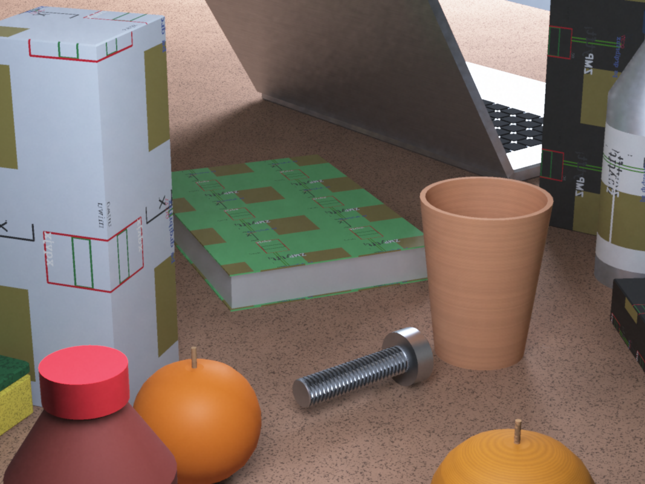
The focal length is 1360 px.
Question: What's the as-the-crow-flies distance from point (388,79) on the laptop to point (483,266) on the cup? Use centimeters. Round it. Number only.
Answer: 38

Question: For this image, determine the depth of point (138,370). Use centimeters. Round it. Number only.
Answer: 72

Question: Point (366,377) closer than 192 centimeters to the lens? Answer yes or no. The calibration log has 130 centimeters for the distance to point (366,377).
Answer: yes

